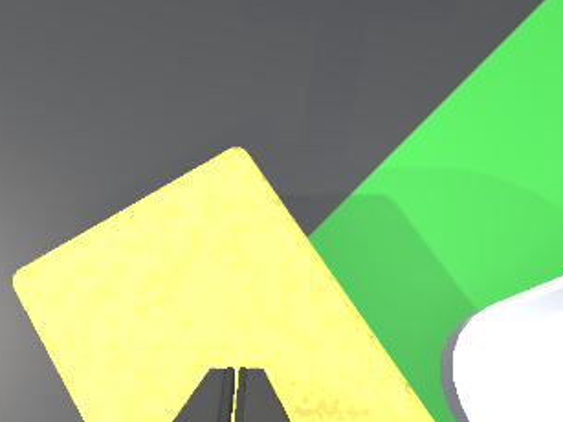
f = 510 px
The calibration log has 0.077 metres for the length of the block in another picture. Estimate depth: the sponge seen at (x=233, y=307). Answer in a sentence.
The distance between the lens and the sponge seen at (x=233, y=307) is 0.128 metres.
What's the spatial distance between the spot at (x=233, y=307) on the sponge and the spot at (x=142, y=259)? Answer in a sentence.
Taking depth into account, the spot at (x=233, y=307) on the sponge and the spot at (x=142, y=259) are 0.027 metres apart.
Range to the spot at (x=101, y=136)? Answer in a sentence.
The depth at the spot at (x=101, y=136) is 0.184 metres.
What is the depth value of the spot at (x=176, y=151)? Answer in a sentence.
The z-distance from the camera to the spot at (x=176, y=151) is 0.182 metres.
